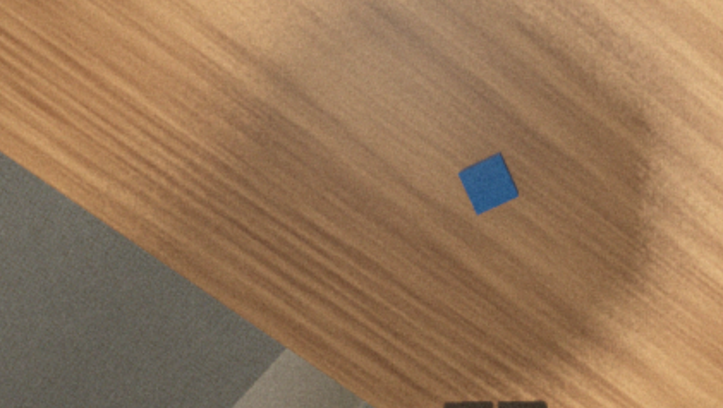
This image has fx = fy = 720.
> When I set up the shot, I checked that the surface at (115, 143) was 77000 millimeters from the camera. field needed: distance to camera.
It looks closer to 417 millimeters, so I'd double-check that 77000 millimeters.
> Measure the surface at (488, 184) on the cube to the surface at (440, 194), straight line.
Approx. 36 millimeters
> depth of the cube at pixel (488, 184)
Approx. 355 millimeters
